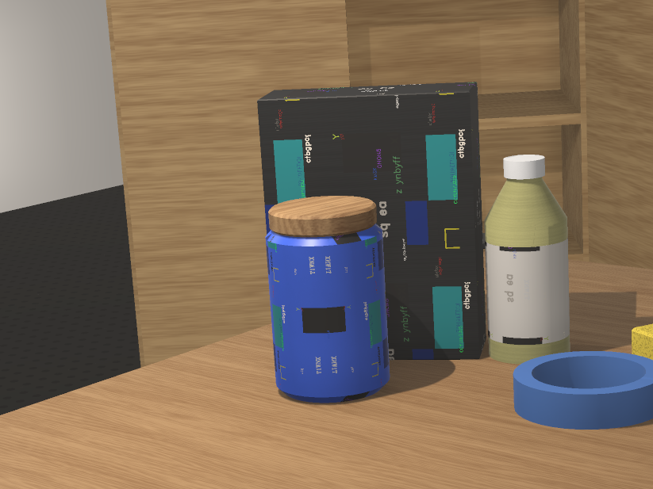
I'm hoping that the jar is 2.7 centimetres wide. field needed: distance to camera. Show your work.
Actual span: about 8.0 cm
Edge pixels: (270, 303), (384, 295)
Span in pixels = sqrt((384 - 270)^2 + (303 - 295)^2) = 114 px
Focal length: about 1650 px
Depth = focal length * actual span / span in pixels = 1650 * 8.0 / 114 = 115.8 cm
